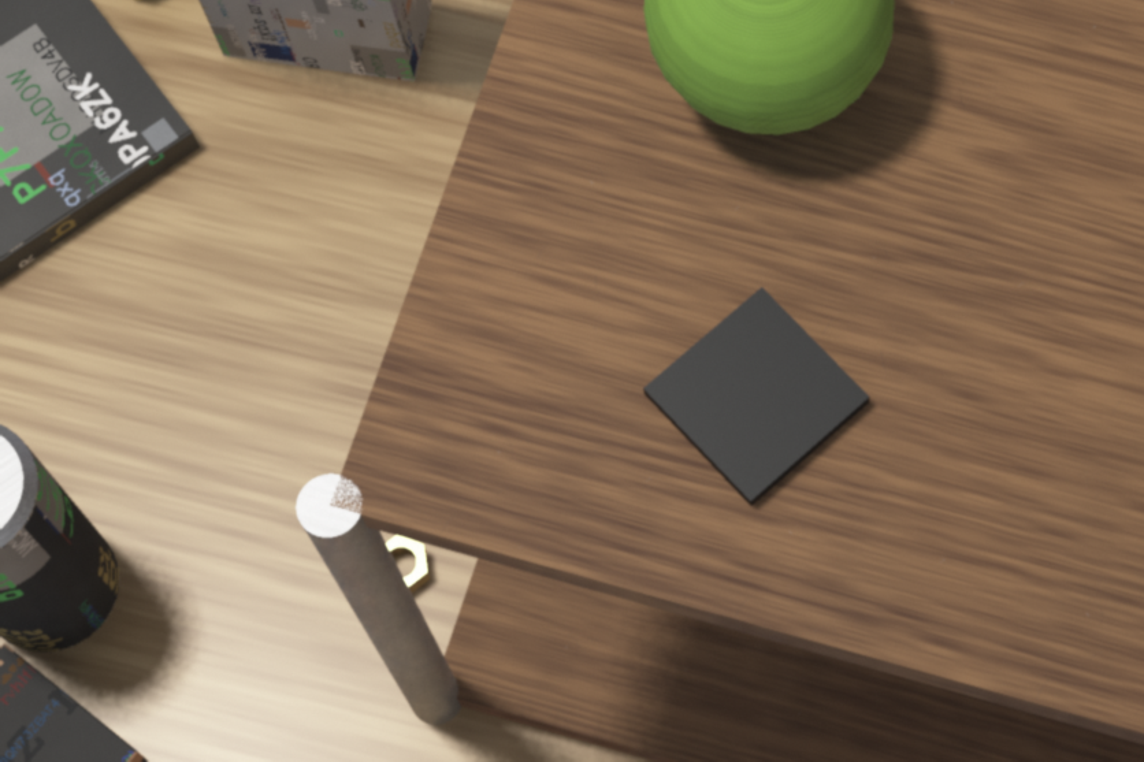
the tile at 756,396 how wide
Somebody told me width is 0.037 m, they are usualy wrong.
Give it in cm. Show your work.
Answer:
Depth: about 89.5 cm
Opposite edges: (696, 449), (815, 341)
Size in pixels = sqrt((815 - 696)^2 + (449 - 341)^2) = 161 px
Focal length: about 2950 px
Real size = depth * size in pixels / focal length = 89.5 * 161 / 2950 = 4.9 cm
